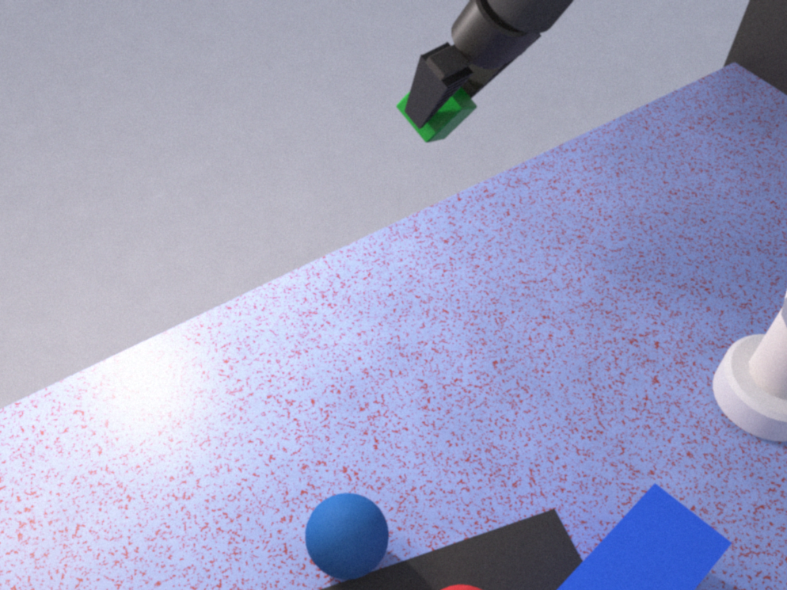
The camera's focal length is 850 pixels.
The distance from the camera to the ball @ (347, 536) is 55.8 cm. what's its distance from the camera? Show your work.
Depth = 55.8 cm (as stated)
Answer: 55.8 cm
